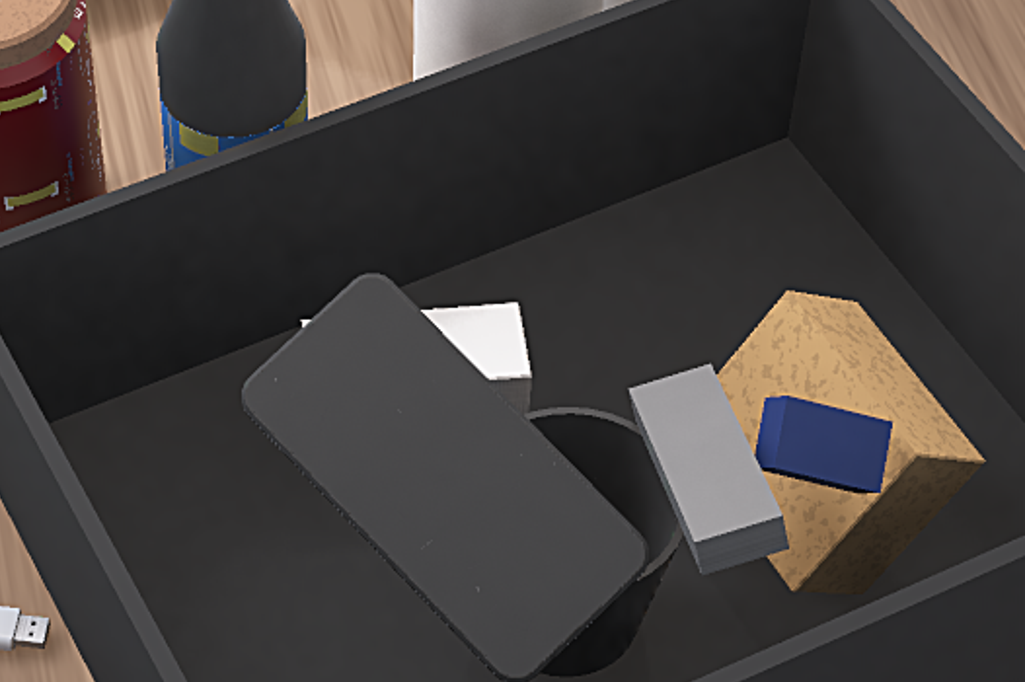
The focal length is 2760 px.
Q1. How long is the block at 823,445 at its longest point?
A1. Around 47 mm.

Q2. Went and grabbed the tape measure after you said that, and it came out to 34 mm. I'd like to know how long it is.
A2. 34 mm.

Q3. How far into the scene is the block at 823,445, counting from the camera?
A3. Around 731 mm.

